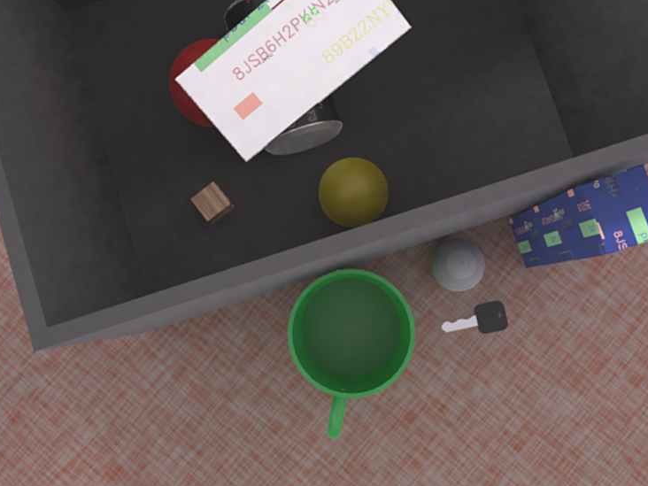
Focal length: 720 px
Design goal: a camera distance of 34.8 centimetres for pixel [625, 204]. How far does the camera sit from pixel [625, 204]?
41.6 centimetres
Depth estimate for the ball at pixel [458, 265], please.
56.4 centimetres
